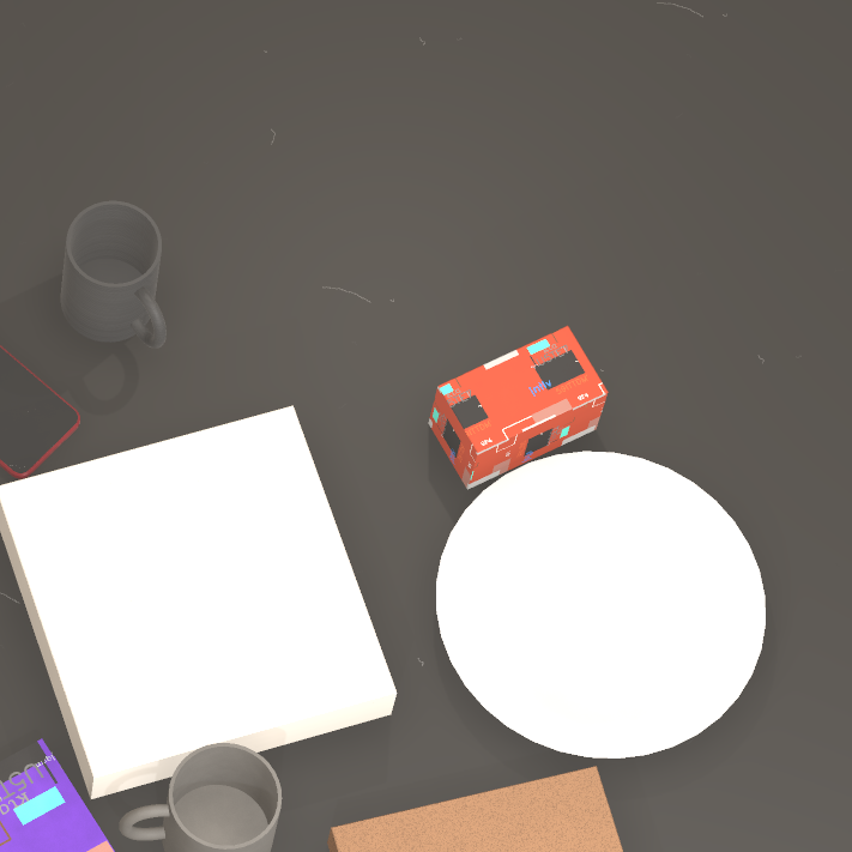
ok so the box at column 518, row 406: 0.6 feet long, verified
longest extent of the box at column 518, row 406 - 0.6 feet
